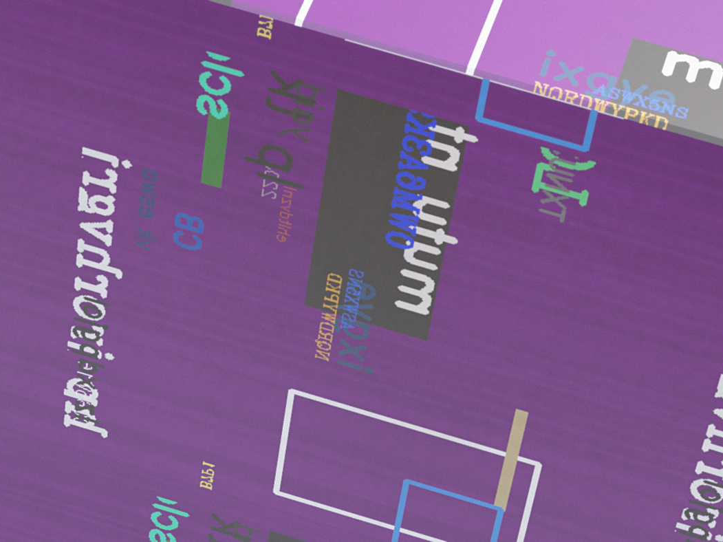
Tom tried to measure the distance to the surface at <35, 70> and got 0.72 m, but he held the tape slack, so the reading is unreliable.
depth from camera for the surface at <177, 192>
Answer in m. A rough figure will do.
0.56 m
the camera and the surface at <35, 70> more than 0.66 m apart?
no
